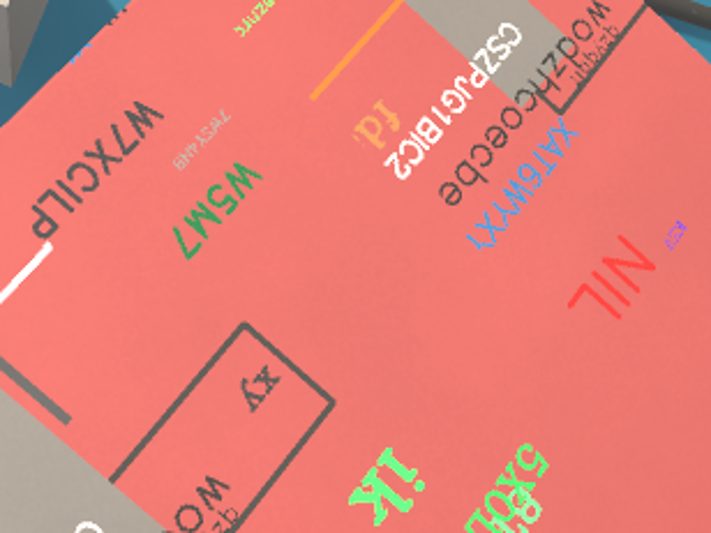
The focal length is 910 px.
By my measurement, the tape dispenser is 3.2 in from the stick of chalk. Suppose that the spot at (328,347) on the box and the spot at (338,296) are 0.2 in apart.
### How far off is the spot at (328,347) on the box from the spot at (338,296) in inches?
0.2 in

